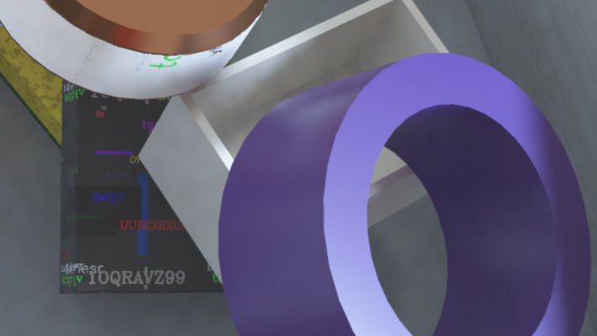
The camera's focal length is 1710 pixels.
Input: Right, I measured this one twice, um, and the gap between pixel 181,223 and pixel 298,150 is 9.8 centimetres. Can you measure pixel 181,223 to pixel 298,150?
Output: 9.8 centimetres
